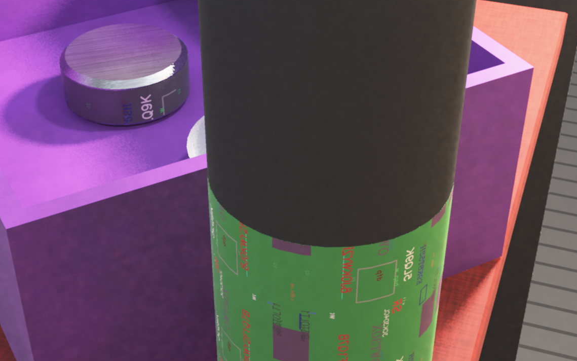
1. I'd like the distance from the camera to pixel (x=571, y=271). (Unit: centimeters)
Roughly 179 cm
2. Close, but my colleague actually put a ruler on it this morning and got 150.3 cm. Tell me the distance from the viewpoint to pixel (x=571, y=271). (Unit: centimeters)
150.3 cm
